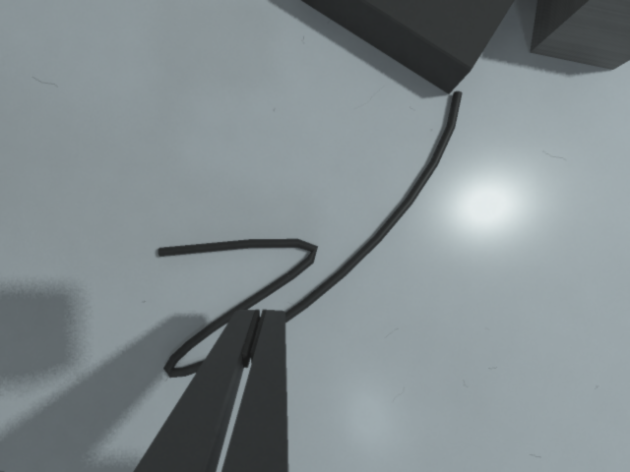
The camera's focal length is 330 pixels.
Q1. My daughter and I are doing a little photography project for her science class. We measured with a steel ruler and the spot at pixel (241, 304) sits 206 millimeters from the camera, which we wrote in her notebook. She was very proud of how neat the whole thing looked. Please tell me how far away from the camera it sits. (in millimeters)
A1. 206 millimeters

